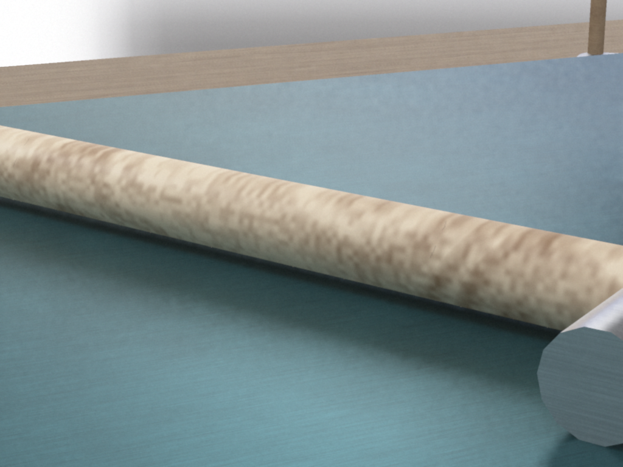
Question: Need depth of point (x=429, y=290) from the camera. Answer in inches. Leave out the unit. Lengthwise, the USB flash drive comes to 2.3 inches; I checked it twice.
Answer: 13.6

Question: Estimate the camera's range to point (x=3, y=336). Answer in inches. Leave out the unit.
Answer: 13.2

